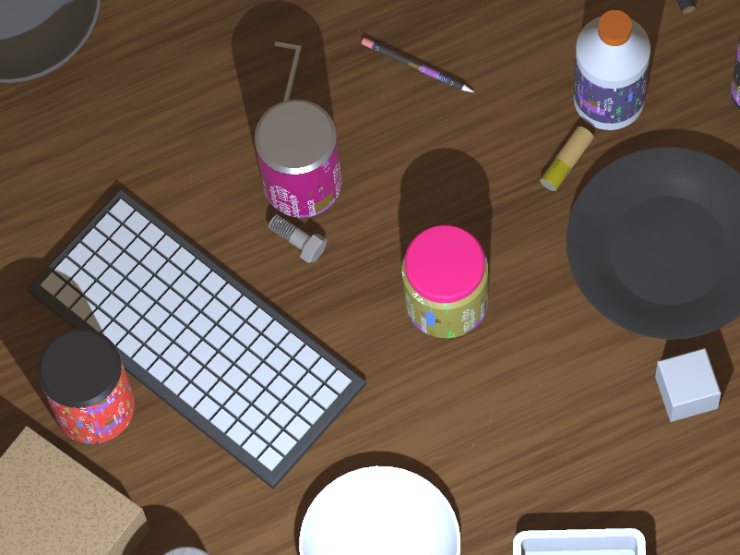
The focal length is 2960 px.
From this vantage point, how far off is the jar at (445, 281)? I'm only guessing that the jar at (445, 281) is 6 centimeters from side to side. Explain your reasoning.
True size ≈ 7.6 cm
Opposite edges: (402, 281), (487, 281)
Apparent size = 487 - 402 = 85 px
Depth = focal length × true size / apparent size = 2960 × 7.6 / 85 = 264.7 cm
